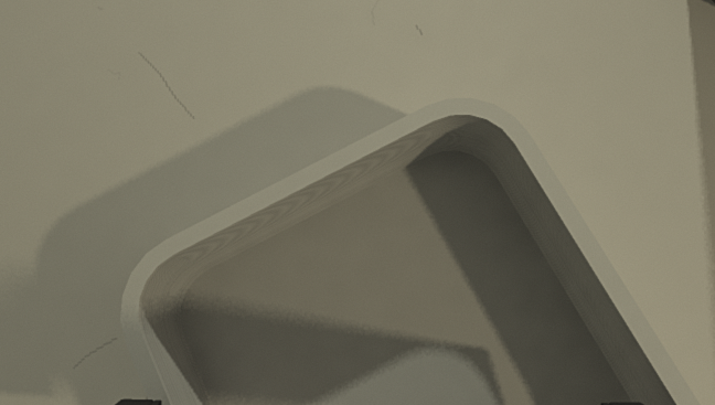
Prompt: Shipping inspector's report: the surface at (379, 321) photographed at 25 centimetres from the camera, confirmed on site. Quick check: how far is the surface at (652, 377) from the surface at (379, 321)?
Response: 10 centimetres

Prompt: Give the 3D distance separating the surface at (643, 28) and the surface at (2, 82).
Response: 31 centimetres

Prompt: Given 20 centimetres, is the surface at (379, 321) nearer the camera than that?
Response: no

